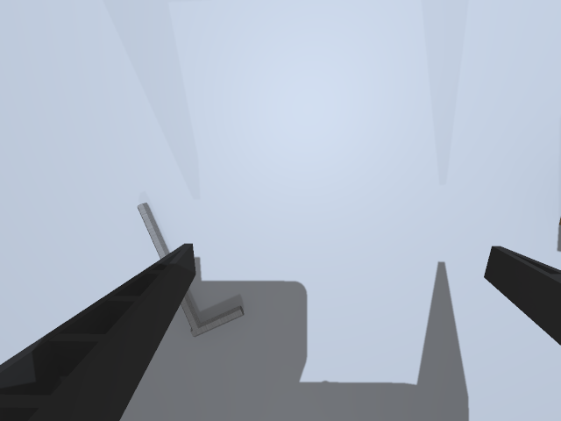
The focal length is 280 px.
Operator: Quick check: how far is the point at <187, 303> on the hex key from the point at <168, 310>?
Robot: 4.3 centimetres
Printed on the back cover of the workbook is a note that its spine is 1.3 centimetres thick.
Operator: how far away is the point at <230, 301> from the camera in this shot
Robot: 12.7 centimetres
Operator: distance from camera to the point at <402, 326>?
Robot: 12.9 centimetres
